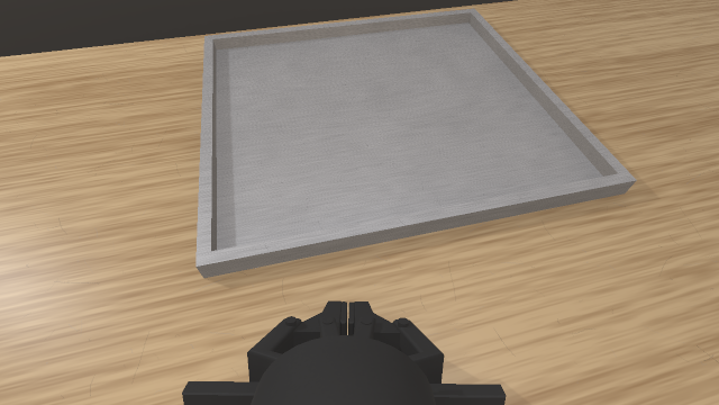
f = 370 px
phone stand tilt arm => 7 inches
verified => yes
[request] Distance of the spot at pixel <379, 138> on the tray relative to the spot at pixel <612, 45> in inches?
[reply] Approximately 11 inches
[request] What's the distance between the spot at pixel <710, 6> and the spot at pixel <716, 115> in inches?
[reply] Approximately 9 inches
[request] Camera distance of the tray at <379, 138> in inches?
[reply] Approximately 10 inches
